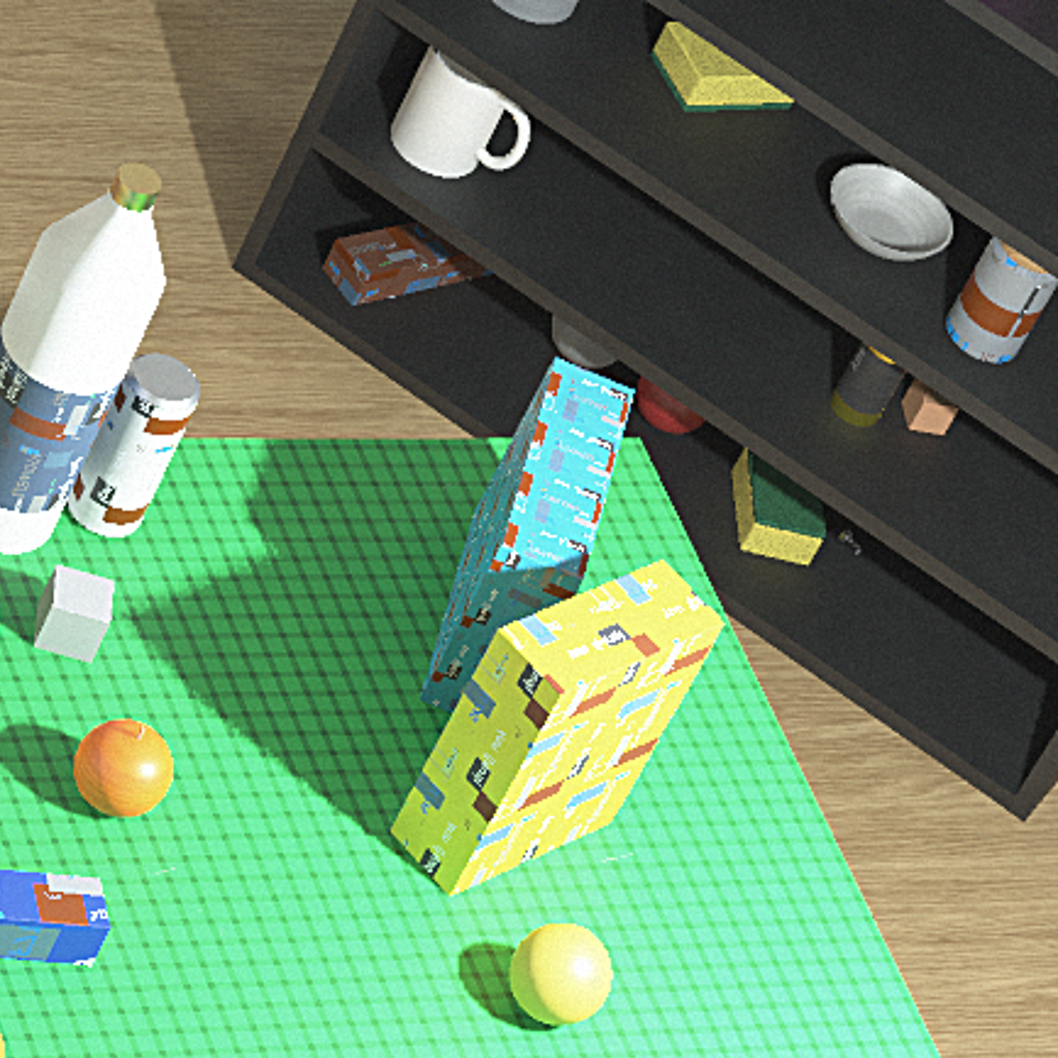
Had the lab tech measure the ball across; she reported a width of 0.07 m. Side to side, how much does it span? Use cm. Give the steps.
True size = 7.0 cm (your figure)
There's nothing to calculate: the width is 7.0 cm.
